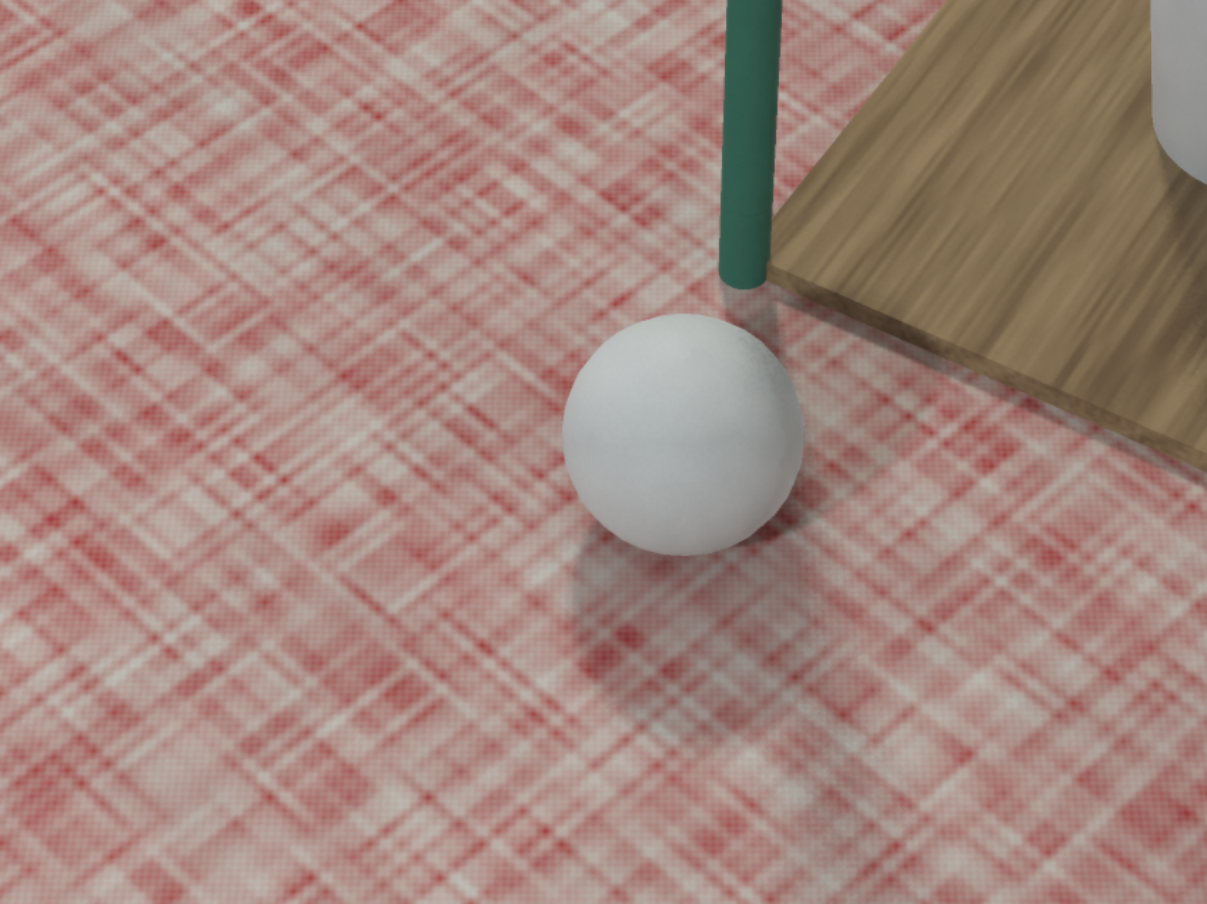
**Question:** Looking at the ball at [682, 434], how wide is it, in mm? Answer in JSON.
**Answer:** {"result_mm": 55}

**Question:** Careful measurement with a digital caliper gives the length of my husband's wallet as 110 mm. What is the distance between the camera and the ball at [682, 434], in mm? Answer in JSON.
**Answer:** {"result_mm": 721}

